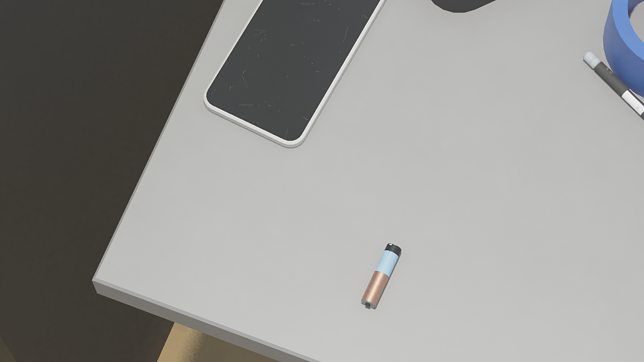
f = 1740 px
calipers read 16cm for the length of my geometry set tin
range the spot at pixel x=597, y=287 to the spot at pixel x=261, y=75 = 27cm
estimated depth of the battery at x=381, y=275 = 114cm
